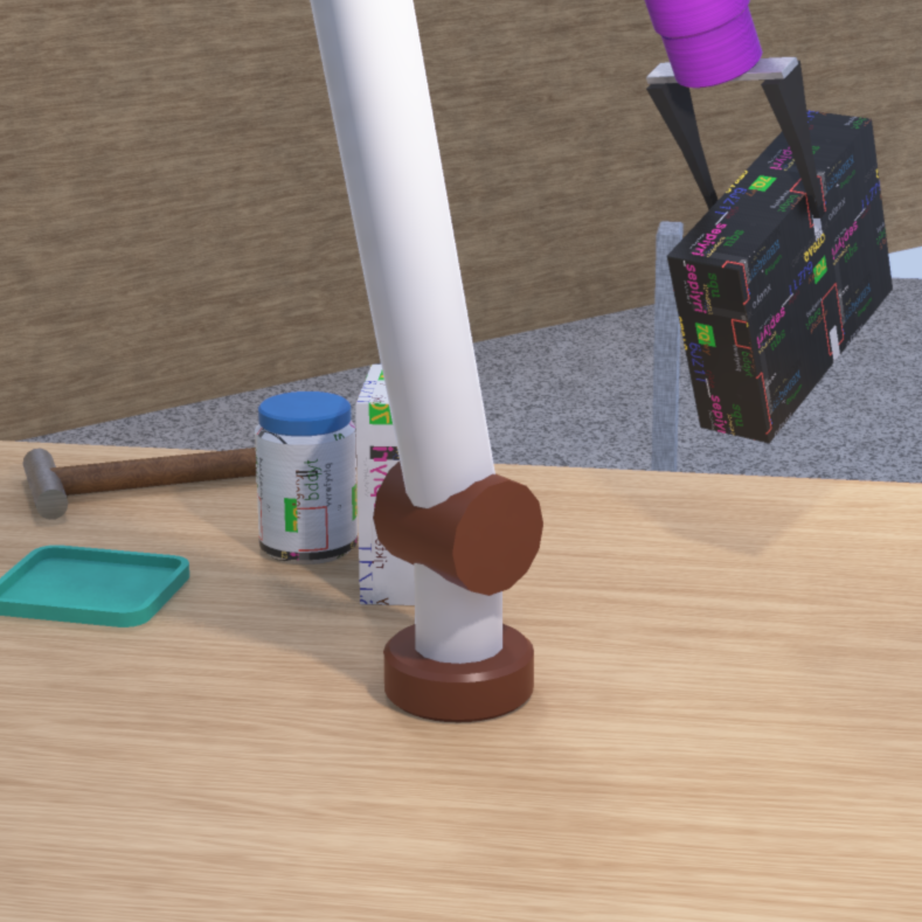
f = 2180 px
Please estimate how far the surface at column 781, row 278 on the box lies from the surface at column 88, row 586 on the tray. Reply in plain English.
I'd say 0.58 metres.

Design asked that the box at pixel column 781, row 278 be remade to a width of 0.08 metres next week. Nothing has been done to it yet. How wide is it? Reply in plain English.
Somewhere near 0.23 metres.

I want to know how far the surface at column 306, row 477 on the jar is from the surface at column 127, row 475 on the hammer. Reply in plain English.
The distance is about 0.25 metres.

